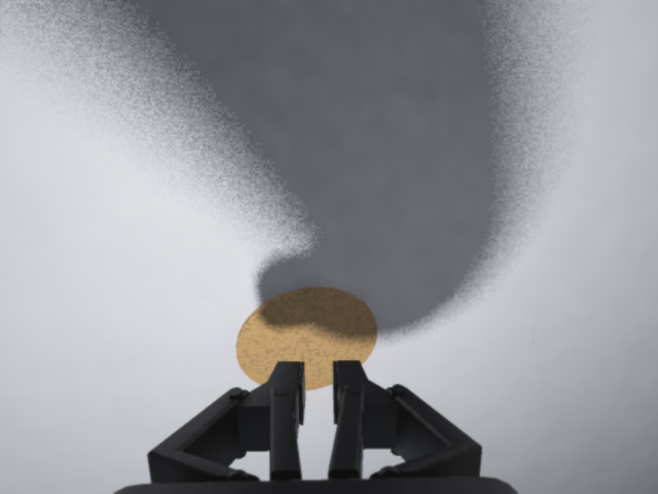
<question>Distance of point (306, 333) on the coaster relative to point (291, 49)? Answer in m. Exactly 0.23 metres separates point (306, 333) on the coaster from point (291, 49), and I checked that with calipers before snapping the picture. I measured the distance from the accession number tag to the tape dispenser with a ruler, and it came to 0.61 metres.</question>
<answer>0.23 metres</answer>
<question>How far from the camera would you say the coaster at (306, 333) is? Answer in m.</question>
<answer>~0.321 metres</answer>
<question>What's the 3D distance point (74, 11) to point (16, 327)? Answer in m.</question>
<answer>~0.23 metres</answer>
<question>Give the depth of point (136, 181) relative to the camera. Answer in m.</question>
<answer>~0.223 metres</answer>
